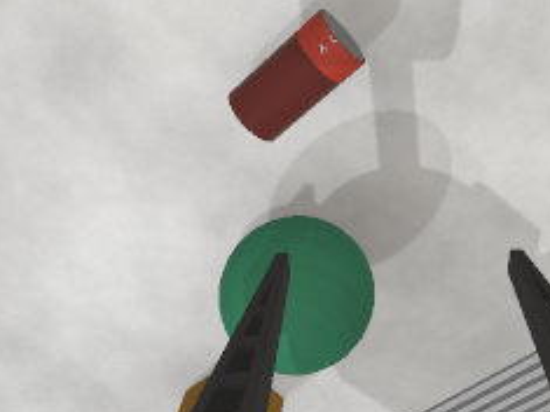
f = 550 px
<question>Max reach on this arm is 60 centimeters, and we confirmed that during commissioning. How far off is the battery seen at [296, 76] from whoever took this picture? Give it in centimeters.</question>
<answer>19.9</answer>
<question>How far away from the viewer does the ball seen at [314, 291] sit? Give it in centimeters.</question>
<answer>20.8</answer>
